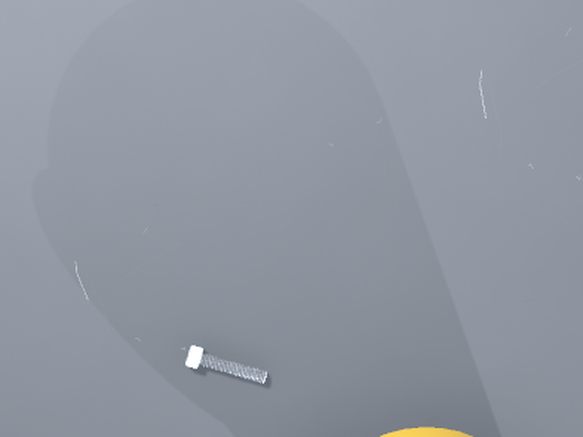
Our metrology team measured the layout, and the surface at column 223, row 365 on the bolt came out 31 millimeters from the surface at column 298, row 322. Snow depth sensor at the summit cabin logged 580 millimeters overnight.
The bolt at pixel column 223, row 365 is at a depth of 229 millimeters.
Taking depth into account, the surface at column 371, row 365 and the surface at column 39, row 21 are 159 millimeters apart.
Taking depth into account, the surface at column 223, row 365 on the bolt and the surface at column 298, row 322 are 31 millimeters apart.
